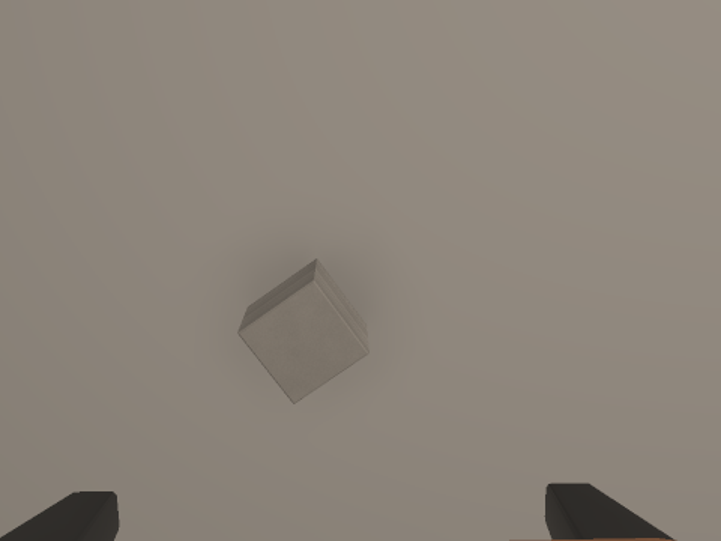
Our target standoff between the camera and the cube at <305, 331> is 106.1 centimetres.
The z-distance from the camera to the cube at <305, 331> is 37.9 centimetres.
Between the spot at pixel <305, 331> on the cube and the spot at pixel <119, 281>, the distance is 10.6 centimetres.
